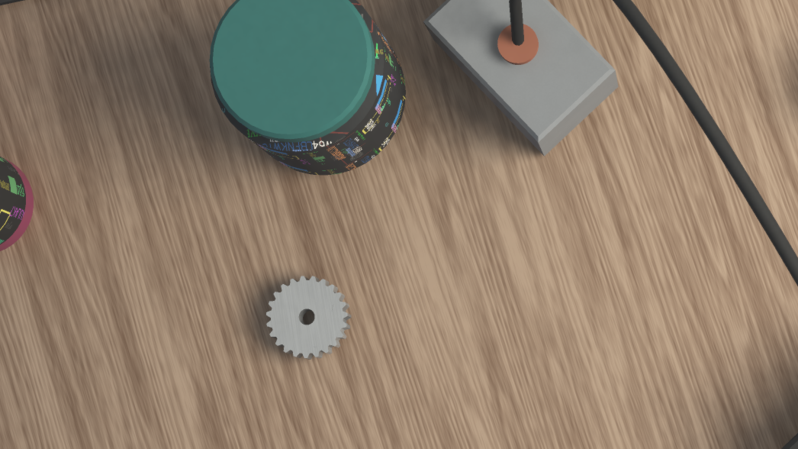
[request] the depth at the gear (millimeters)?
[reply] 1224 millimeters
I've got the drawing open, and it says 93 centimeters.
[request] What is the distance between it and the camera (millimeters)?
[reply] 930 millimeters
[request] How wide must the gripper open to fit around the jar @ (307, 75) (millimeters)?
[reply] 63 millimeters
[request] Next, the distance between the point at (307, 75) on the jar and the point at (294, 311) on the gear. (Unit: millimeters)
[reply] 113 millimeters
